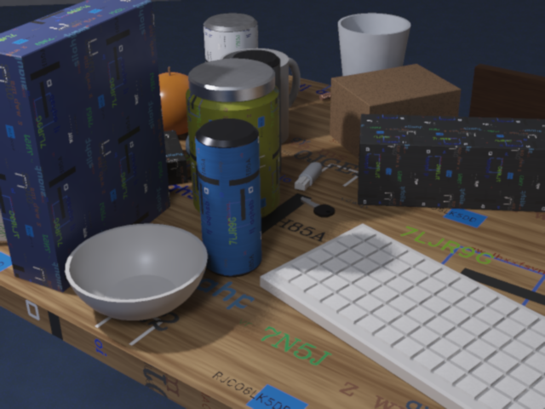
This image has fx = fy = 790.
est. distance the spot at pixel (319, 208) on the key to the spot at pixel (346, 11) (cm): 332.6
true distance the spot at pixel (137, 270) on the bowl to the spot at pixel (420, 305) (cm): 24.9
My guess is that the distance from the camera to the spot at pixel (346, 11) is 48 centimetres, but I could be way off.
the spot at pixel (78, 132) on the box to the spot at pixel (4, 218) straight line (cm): 10.1
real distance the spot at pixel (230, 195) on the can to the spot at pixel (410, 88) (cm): 32.8
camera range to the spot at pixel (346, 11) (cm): 397
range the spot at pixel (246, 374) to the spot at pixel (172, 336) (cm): 7.5
